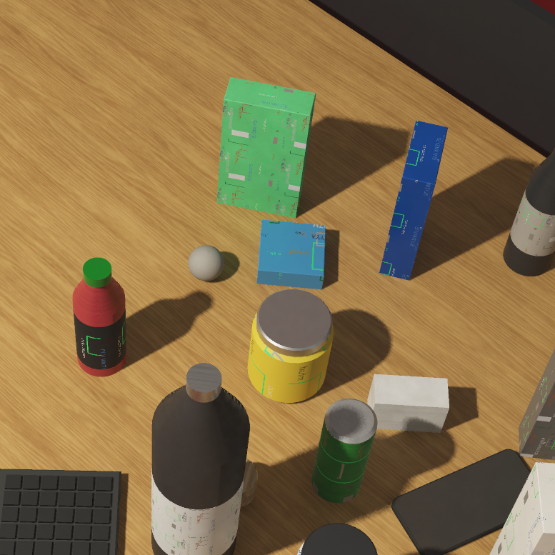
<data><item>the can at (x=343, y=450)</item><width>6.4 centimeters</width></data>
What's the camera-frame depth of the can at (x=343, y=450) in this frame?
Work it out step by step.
True span = 6.4 cm (as stated)
Opposite edges: (318, 444), (368, 457)
Apparent span = √((368 − 318)² + (457 − 444)²) = 52 px
Focal length ≈ 1270 px
Distance = focal length × true span ÷ apparent span = 1270 × 6.4 ÷ 52 = 156.3 cm
